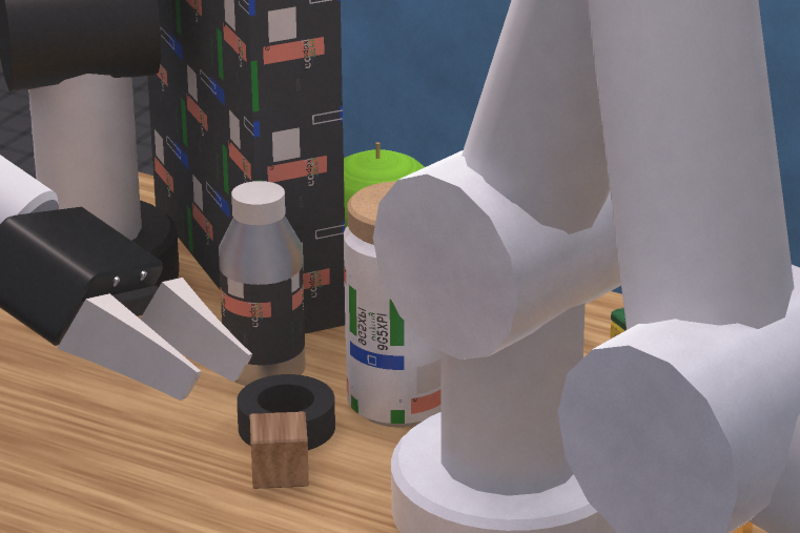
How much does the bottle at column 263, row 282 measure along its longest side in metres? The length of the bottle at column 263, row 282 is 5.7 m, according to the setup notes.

About 0.11 m, going by the photo. Is 5.7 m a typo?

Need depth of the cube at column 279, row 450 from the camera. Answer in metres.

1.32 m

